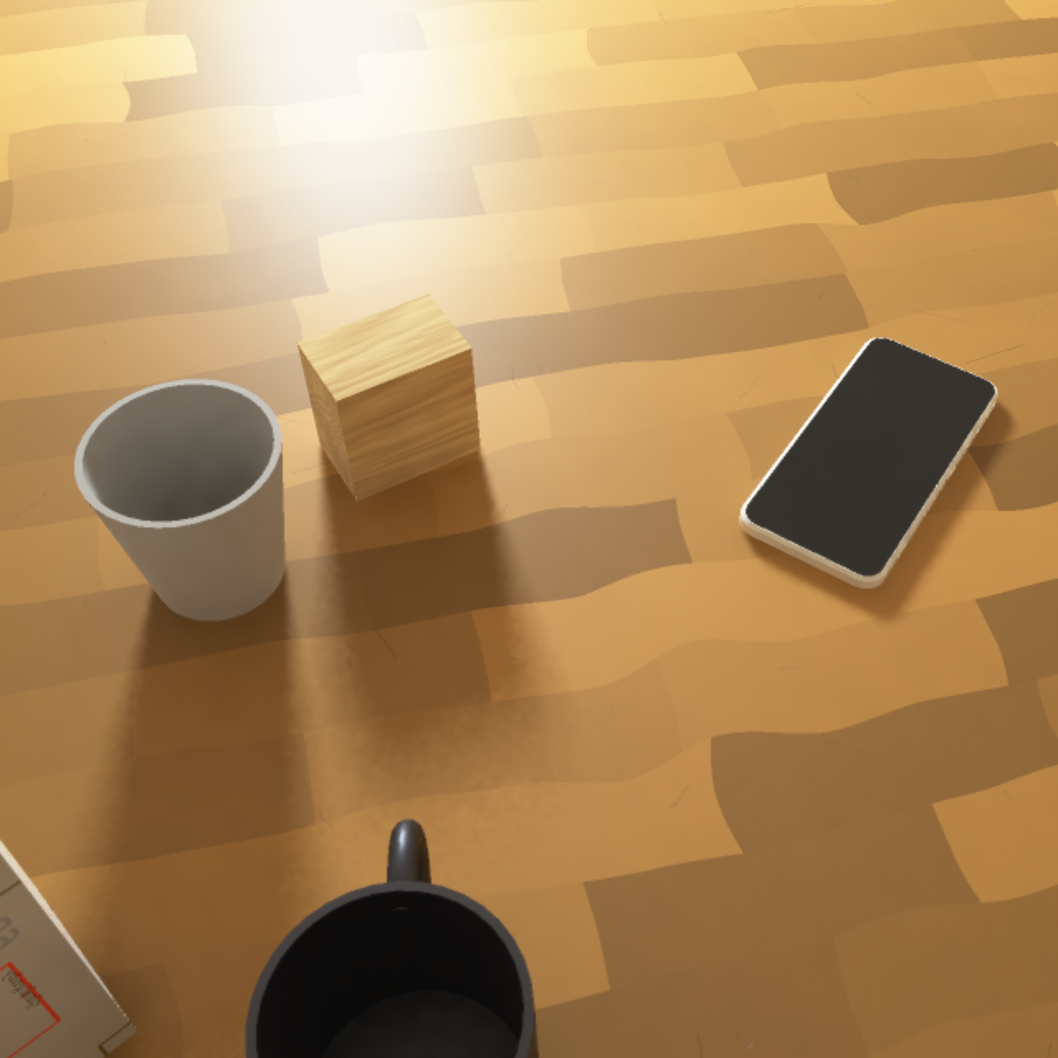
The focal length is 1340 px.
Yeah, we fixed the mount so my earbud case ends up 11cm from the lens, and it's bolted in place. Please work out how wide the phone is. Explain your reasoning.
Distance from the camera: about 63.5 cm
Opposite edges: (809, 420), (935, 499)
Size in pixels = sqrt((935 - 809)^2 + (499 - 420)^2) = 149 px
Real size = distance from the camera * size in pixels / focal length = 63.5 * 149 / 1340 = 7.1 cm
